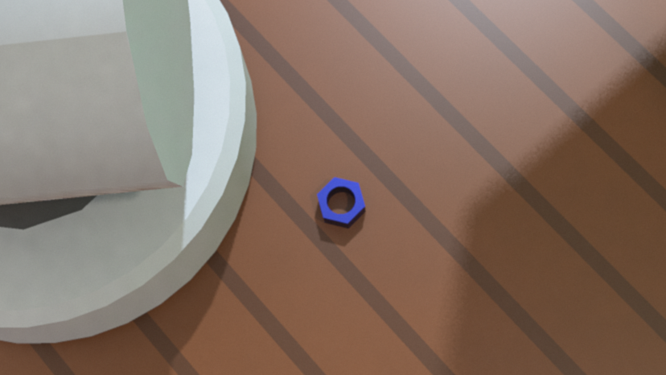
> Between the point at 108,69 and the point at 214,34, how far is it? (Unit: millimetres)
114 mm.
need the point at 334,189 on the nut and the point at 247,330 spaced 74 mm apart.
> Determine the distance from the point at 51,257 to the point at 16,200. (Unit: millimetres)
55 mm.
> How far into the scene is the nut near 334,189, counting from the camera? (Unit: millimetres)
373 mm.
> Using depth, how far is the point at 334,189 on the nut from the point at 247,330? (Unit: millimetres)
49 mm.
